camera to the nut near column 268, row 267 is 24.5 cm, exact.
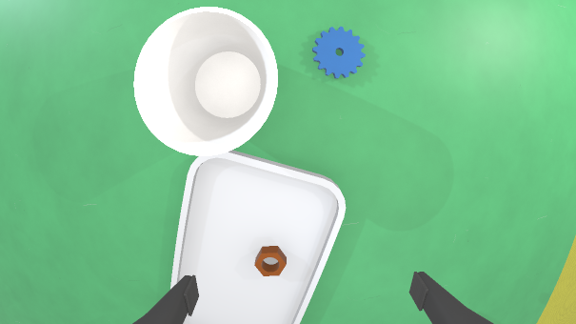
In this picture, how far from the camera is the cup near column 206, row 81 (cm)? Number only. 21.3
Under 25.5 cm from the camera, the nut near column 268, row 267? yes
